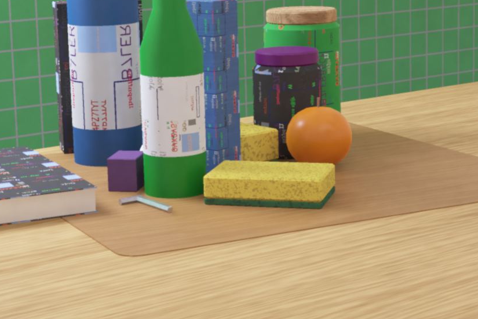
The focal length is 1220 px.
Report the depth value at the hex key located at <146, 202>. about 112.1 centimeters
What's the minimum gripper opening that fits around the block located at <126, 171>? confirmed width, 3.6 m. About 3.6 centimeters, going by the photo. Is 3.6 m a typo?
